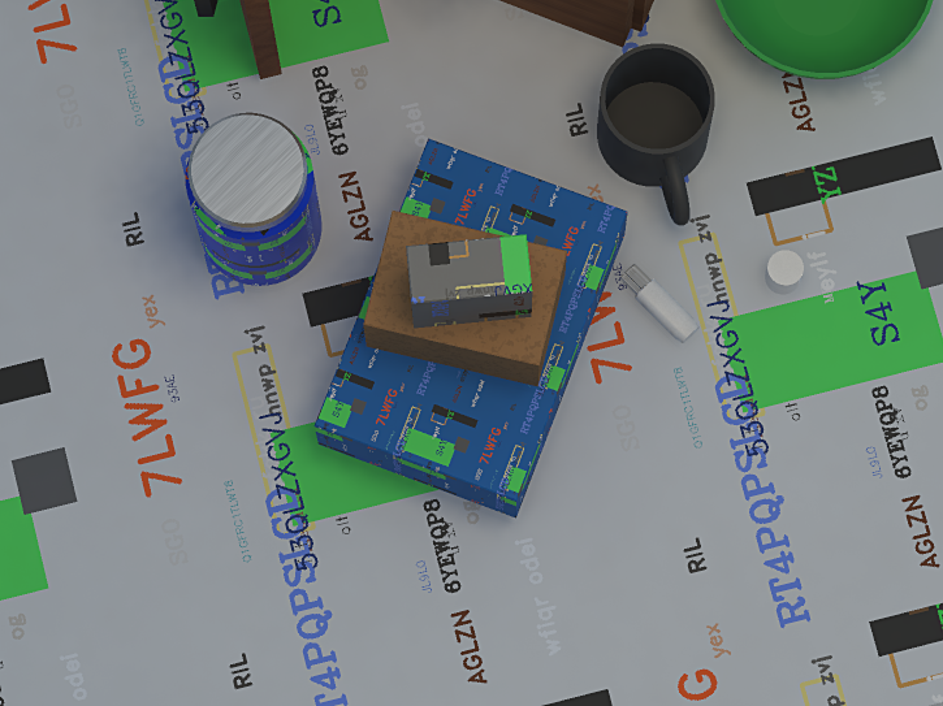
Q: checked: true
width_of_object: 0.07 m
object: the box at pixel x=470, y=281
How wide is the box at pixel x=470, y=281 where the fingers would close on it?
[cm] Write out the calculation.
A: Actual size ~ 7.0 cm, as given
So the width is 7.0 cm.
